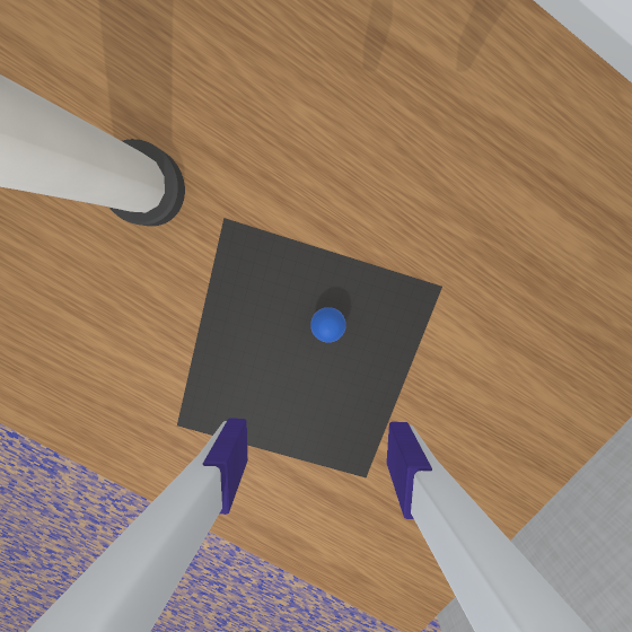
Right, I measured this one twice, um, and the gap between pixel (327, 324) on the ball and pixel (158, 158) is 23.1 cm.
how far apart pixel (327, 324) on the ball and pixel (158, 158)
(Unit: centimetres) It's 23.1 cm.
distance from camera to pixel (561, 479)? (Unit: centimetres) The depth is 37.3 cm.
